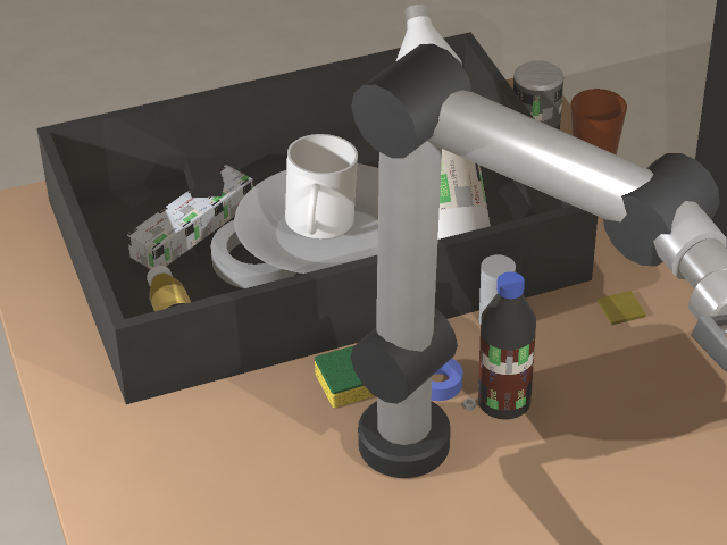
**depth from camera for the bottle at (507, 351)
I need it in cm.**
About 200 cm.

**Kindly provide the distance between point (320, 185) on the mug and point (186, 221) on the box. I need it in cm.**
About 20 cm.

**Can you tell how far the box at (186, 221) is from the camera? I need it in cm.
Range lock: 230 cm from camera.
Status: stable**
230 cm.

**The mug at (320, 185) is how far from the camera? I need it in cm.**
About 222 cm.

